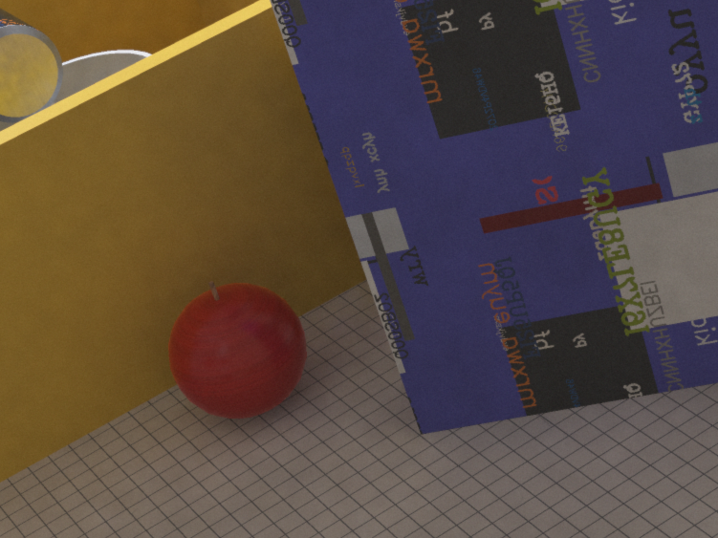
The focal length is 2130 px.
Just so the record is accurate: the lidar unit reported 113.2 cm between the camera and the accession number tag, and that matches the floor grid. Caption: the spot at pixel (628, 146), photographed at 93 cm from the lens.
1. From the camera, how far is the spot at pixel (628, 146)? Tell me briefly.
The depth is 93 cm.
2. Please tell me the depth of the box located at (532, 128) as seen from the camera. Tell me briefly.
The depth is 92.9 cm.
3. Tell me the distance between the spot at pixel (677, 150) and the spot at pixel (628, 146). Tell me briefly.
I get 2.1 cm.
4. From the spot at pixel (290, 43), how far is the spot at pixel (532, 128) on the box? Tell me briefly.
Straight line: 11.2 cm.
